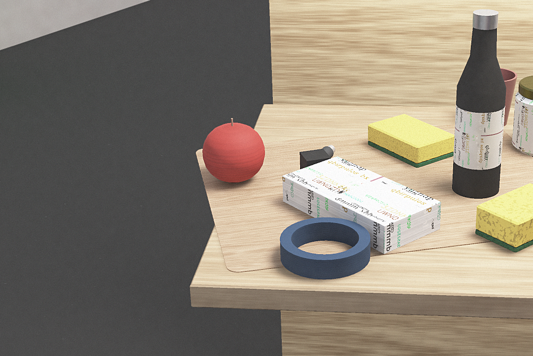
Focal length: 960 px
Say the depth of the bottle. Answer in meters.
Its depth is about 1.159 m.
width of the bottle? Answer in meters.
Looks like 0.058 m.
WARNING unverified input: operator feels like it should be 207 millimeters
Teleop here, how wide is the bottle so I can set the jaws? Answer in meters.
I'd estimate 0.058 m.
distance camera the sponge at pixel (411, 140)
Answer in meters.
That's 1.302 m.
